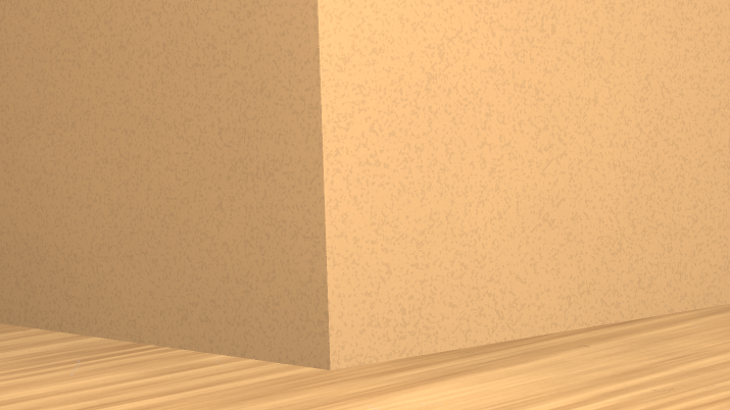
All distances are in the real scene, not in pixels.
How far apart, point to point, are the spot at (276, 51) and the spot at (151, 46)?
About 1.6 inches

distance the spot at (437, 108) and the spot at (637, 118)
About 2.3 inches

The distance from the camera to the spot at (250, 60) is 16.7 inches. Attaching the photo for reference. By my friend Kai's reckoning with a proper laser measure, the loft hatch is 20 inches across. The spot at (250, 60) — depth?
16.7 inches

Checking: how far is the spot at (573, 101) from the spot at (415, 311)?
About 2.5 inches

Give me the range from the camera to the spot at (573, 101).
About 17.9 inches

